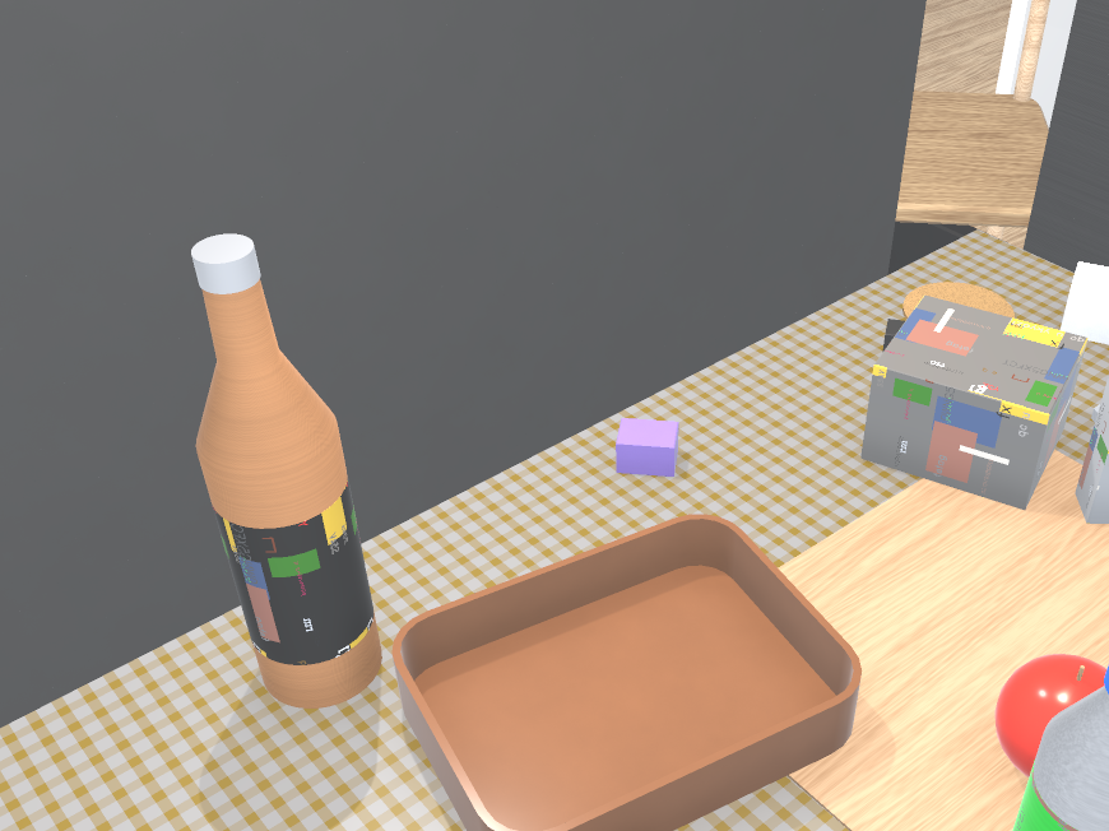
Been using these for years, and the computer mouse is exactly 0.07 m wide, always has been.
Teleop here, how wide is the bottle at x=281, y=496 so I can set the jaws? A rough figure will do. Approximately 0.07 m
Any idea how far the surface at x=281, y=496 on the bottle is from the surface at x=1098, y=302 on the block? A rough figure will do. Approximately 0.73 m
